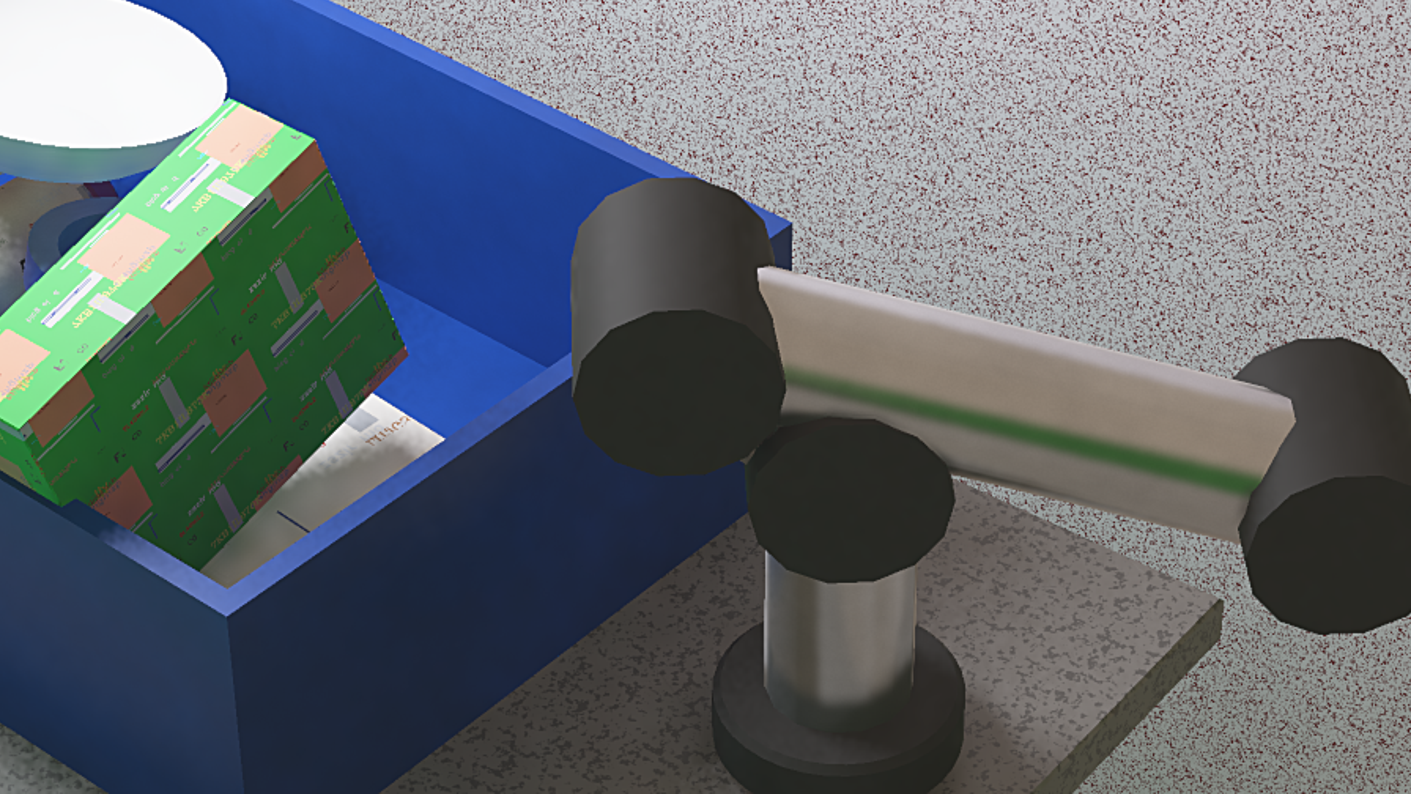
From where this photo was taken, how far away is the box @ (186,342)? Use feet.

about 6 feet

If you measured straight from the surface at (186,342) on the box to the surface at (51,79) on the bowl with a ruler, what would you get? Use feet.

about 1.3 feet

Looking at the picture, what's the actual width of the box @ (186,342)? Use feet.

about 0.7 feet

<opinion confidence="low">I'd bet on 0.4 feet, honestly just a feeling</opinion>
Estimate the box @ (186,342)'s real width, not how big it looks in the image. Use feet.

about 0.7 feet

